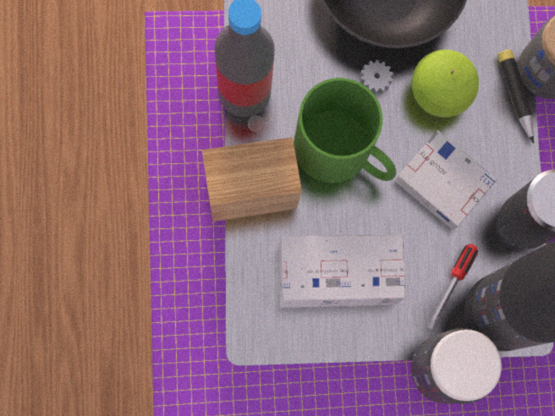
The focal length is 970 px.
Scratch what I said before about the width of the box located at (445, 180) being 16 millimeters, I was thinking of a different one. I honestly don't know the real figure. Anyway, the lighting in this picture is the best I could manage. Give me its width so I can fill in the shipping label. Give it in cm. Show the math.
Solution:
Distance from the camera ≈ 109.0 cm
Opposite edges: (416, 155), (475, 205)
Span in the image = √((475 - 416)² + (205 - 155)²) = 77 px
Physical span = distance from the camera · span in the image / focal length = 109.0 · 77 / 970 = 8.7 cm
